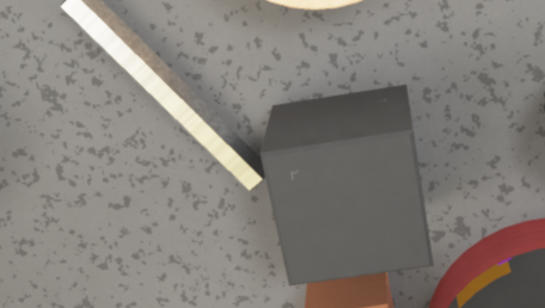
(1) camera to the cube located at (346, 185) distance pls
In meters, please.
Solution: 0.192 m.
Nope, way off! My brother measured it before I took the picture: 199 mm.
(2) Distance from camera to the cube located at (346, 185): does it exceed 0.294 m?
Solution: No.
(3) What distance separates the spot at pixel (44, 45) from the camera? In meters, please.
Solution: 0.227 m.
